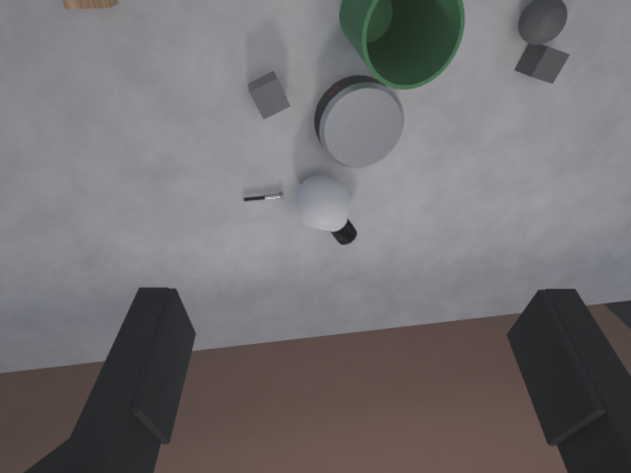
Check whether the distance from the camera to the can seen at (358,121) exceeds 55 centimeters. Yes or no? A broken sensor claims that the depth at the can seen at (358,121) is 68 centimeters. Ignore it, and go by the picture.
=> no
